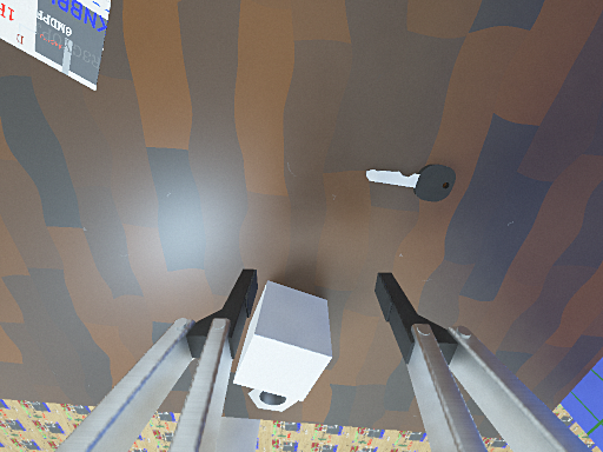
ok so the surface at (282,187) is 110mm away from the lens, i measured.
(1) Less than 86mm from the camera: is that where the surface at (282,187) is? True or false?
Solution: false
